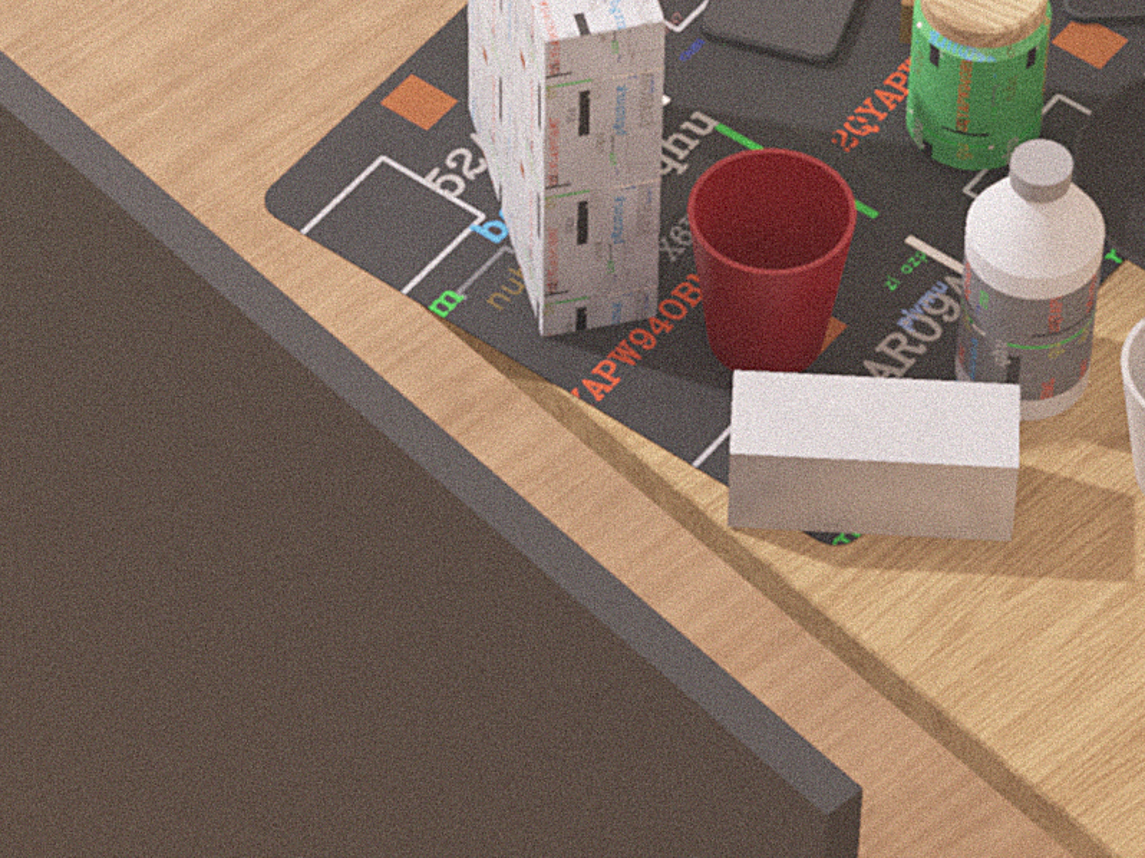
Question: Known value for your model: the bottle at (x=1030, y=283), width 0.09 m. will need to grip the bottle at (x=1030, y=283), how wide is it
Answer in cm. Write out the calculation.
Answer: Actual size = 9.0 cm (your figure)
So the width is 9.0 cm.
